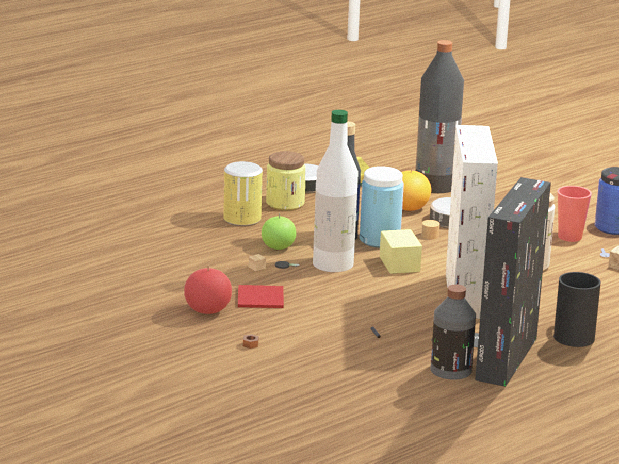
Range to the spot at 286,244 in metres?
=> 3.51
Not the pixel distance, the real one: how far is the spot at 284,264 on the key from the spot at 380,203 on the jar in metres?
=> 0.22
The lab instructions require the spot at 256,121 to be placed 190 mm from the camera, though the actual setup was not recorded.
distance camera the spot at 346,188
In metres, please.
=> 3.39
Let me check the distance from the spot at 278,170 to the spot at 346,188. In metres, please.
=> 0.32
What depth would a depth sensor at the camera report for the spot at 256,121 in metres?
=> 4.19
